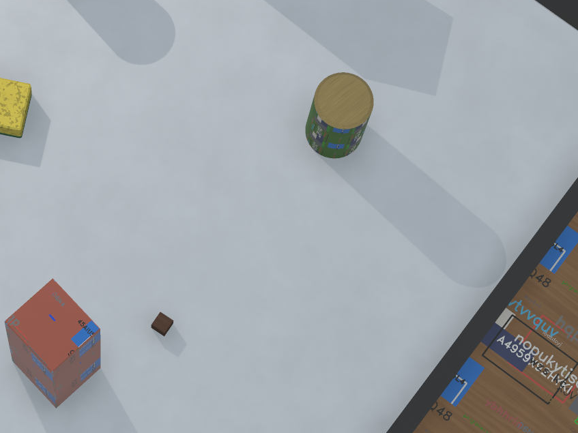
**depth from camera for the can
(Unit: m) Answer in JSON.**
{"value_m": 2.46}

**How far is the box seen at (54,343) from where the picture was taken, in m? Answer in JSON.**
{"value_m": 2.3}

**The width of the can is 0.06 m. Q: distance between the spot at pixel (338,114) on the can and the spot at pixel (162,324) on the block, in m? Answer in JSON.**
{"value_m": 0.28}

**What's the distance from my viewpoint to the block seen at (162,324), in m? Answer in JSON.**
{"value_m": 2.32}

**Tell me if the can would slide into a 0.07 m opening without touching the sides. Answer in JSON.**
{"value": true}

